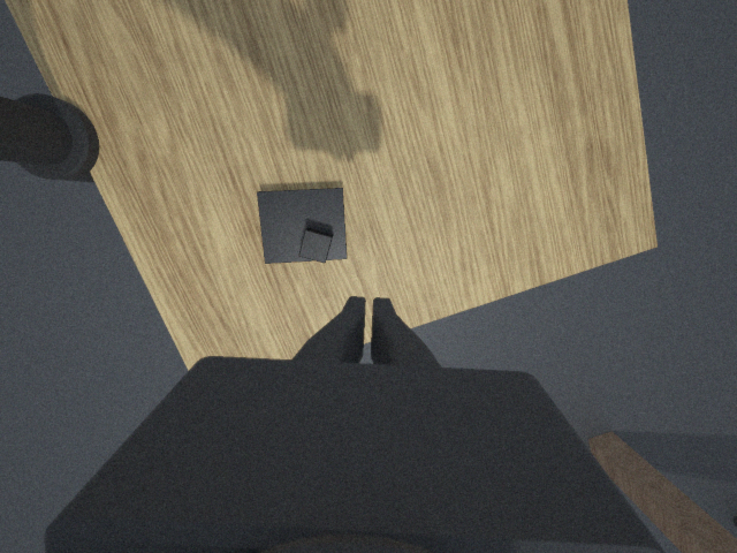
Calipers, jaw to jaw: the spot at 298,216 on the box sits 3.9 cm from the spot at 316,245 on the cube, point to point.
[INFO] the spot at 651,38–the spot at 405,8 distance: 96.8 cm.
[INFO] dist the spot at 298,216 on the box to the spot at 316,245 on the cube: 3.9 cm.
